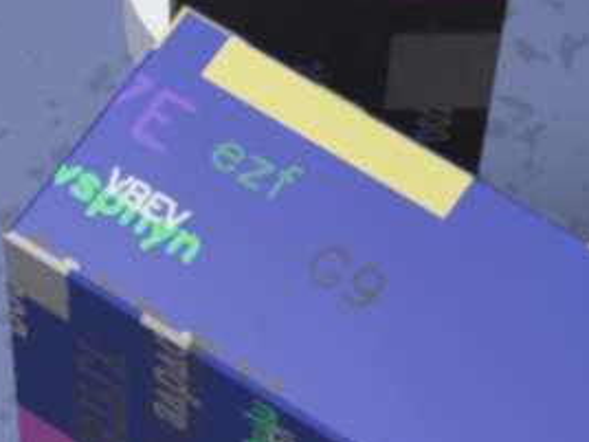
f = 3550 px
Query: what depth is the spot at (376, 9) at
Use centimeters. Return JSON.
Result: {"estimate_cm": 47.1}
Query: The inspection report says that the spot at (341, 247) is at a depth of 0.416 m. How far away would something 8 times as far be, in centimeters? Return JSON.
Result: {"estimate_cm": 332.8}
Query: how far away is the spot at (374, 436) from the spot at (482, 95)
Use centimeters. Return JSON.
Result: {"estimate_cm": 9.9}
